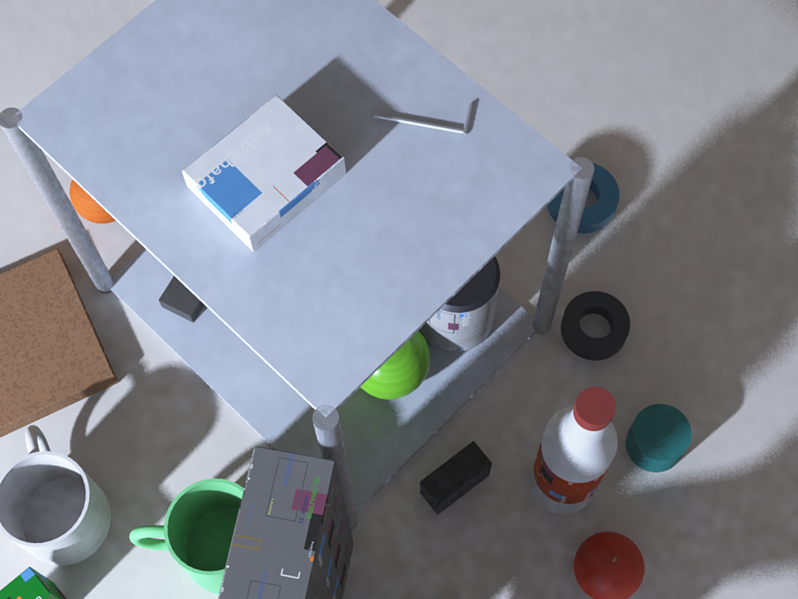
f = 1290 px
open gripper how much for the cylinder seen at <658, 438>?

53 mm

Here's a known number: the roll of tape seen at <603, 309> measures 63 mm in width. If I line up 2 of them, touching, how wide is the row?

126 mm

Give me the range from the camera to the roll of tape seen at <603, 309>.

1240 mm

